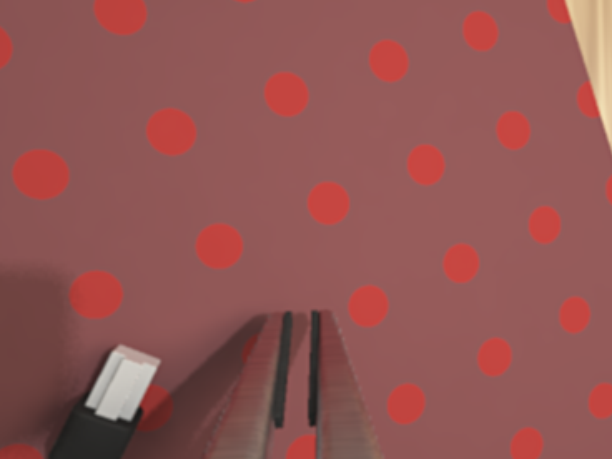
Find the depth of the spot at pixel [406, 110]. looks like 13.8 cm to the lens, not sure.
13.5 cm
